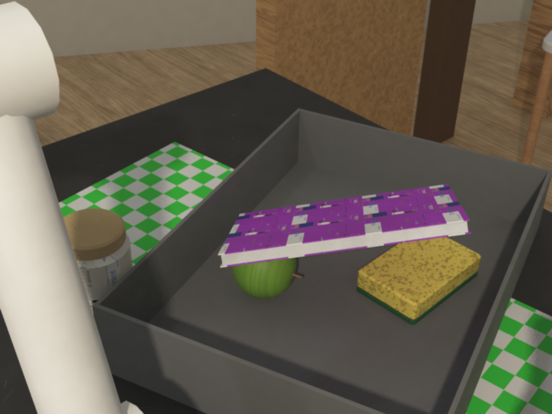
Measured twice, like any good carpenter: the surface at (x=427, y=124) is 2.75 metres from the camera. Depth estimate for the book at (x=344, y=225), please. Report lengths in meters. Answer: Approximately 0.781 metres
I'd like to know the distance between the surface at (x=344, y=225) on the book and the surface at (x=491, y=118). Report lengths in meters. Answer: Approximately 2.347 metres
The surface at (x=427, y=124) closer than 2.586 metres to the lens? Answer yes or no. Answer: No
